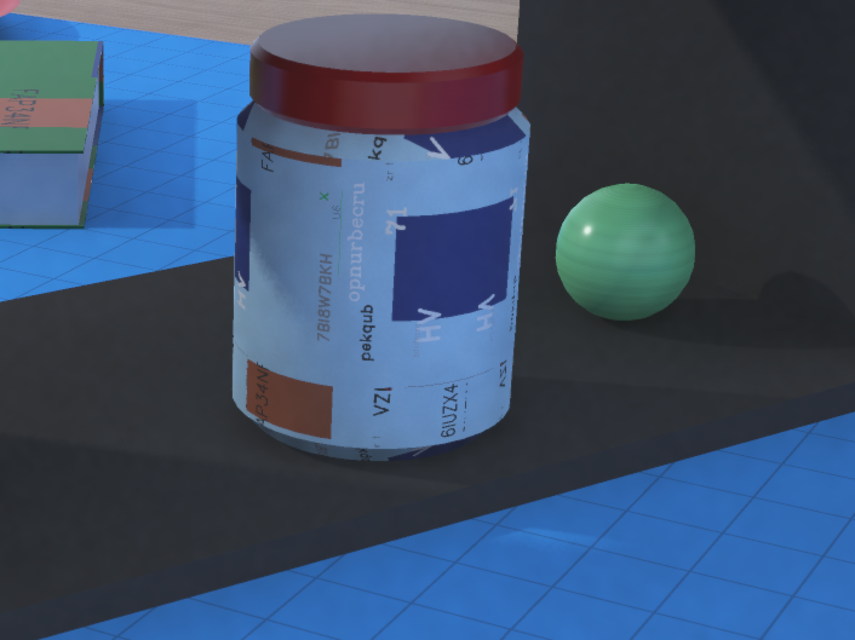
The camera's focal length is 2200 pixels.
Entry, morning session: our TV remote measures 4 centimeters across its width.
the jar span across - 7 centimeters
